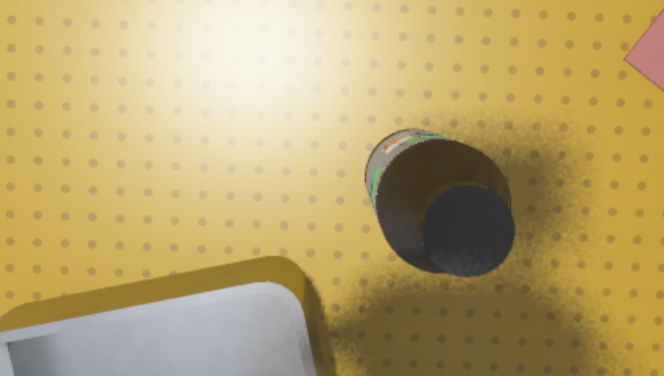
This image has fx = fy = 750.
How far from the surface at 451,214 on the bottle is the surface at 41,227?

26 cm.

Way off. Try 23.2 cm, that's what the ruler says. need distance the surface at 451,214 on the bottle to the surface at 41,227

23.2 cm.

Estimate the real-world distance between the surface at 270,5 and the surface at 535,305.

19.5 cm.

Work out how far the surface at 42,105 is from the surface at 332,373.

19.2 cm.

